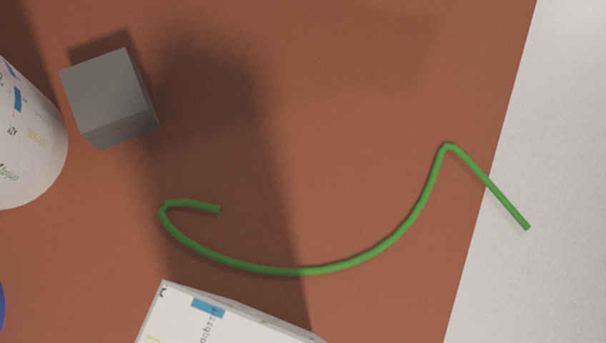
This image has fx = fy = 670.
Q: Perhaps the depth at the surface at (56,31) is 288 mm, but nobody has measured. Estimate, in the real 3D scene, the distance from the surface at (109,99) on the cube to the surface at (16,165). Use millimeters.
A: 48
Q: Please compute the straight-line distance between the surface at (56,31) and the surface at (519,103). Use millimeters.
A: 232
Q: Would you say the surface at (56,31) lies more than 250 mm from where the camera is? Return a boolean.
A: true
